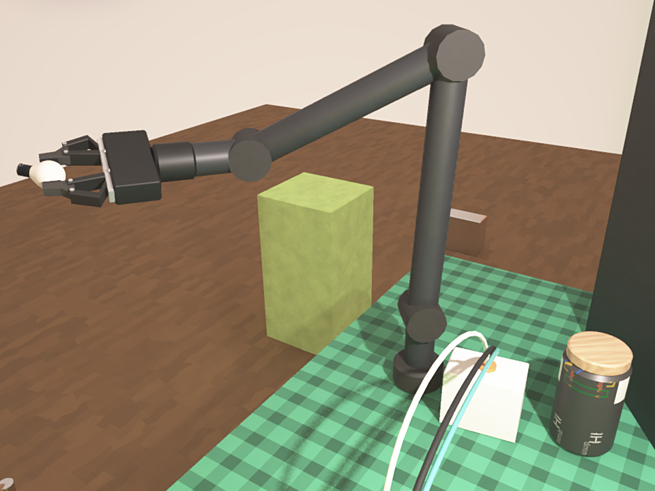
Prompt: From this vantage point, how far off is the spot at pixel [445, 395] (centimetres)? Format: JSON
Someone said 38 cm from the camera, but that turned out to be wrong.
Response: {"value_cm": 73.2}

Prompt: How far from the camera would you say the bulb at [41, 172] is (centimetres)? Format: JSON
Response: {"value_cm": 63.2}

